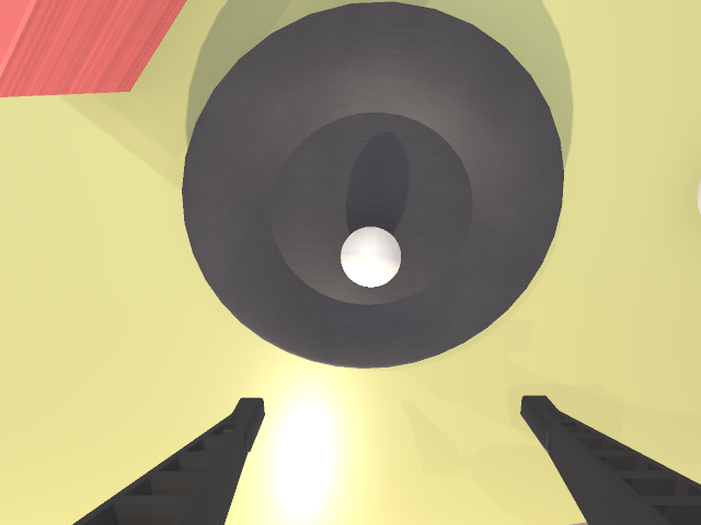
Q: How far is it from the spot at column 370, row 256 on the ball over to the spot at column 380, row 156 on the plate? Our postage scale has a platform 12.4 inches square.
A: Taking depth into account, the spot at column 370, row 256 on the ball and the spot at column 380, row 156 on the plate are 2.5 inches apart.
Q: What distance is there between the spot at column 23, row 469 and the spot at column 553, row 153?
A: A string stretched from the spot at column 23, row 469 to the spot at column 553, row 153 would measure 21.9 inches.
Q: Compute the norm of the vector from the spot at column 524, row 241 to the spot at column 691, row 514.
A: The direct distance between the spot at column 524, row 241 and the spot at column 691, row 514 works out to 7.2 inches.
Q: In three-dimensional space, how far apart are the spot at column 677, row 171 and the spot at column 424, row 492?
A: A straight line from the spot at column 677, row 171 to the spot at column 424, row 492 would be 15.3 inches long.
